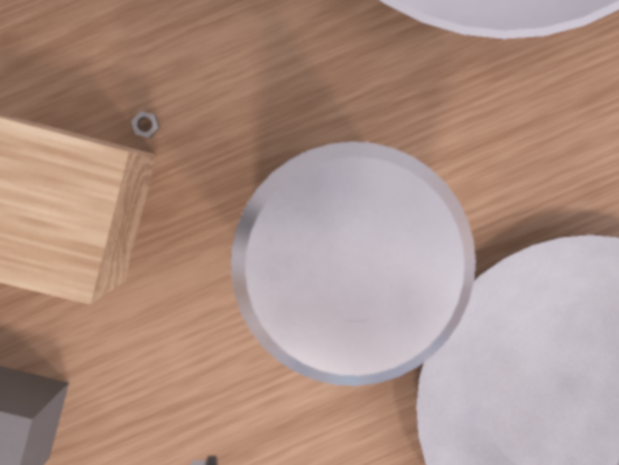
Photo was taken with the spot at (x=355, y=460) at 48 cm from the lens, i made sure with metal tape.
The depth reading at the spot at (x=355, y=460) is 48 cm.
